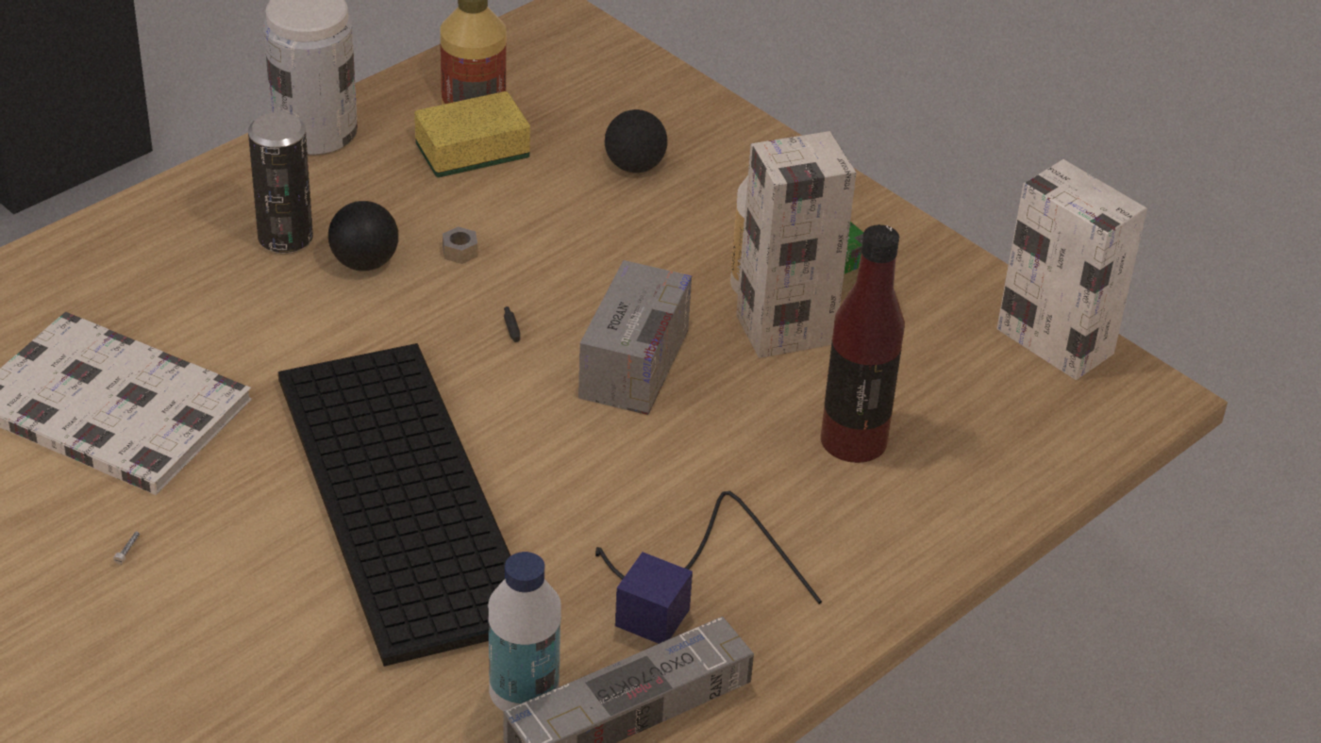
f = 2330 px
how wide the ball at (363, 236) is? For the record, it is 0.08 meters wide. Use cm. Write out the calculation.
Physical size = 8.0 cm (as stated)
There's nothing to calculate: the width is 8.0 cm.
